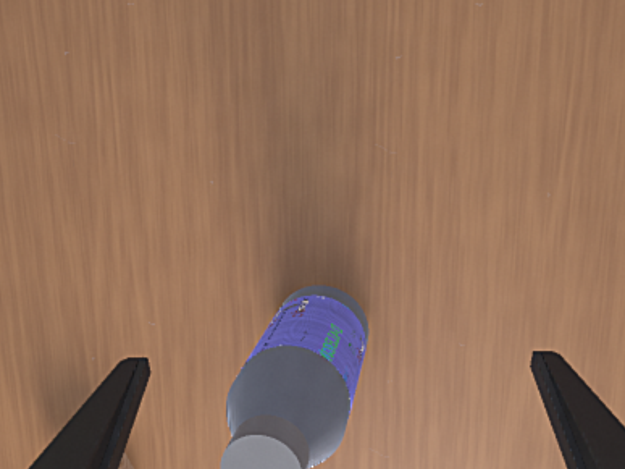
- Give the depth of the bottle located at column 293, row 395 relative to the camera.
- Along the camera's viewing axis, the bottle located at column 293, row 395 is 9.9 inches out.
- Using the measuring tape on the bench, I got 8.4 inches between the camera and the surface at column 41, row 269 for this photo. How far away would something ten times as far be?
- Going by the figure you gave, it's 84 inches.
